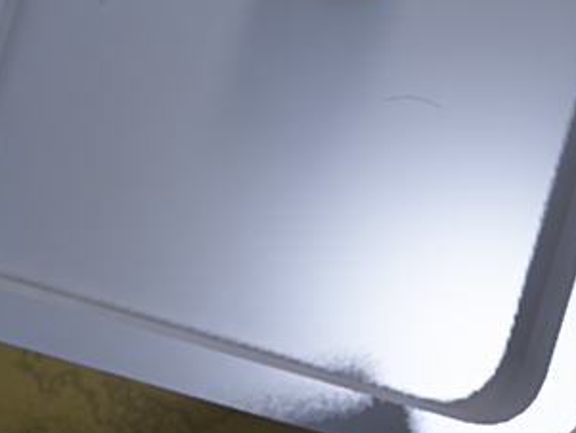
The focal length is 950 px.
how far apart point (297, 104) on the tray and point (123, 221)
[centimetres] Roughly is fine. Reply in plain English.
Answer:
My estimate is 4 cm.
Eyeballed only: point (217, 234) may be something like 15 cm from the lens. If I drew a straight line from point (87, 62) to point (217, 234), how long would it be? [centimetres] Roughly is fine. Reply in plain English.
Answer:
Looks like 4 cm.
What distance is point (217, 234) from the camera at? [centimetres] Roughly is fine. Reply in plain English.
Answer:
Roughly 16 cm from the viewpoint.
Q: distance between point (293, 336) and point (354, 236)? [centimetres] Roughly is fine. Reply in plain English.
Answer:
Close to 2 cm.
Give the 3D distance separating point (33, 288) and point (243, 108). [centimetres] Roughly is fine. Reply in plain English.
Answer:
About 5 cm.
